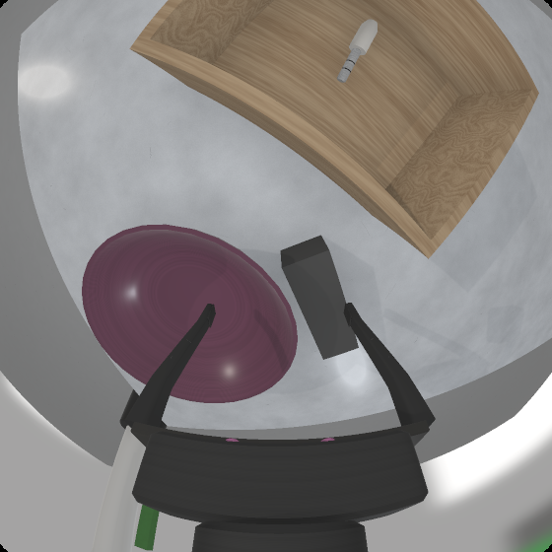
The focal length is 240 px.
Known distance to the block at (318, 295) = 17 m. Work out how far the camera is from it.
Roughly 17 centimetres. The 17 m figure must have the wrong number or unit.
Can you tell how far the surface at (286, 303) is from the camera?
Roughly 14.6 centimetres.
